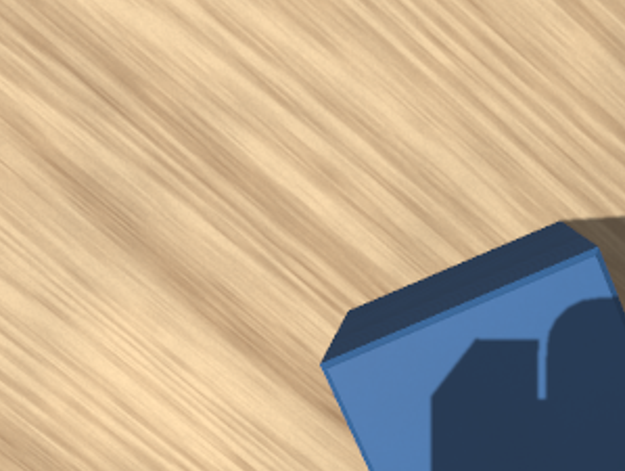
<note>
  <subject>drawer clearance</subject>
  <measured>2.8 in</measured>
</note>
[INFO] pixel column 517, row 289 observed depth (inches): 7
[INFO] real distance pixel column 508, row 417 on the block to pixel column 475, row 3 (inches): 4.3
